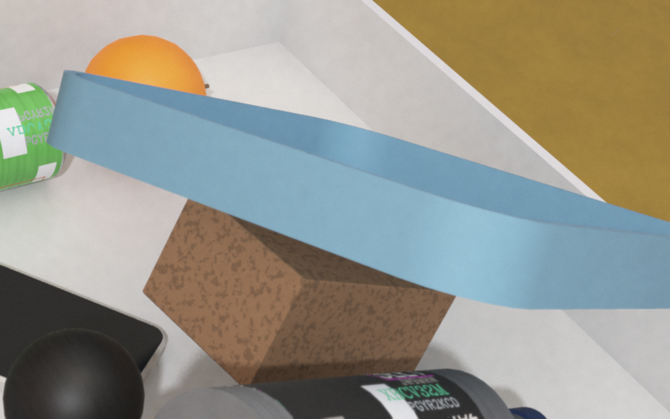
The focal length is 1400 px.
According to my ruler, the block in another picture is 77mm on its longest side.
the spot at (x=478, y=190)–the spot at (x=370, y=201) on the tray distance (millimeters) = 257
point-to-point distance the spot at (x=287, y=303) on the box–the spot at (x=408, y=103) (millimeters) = 324
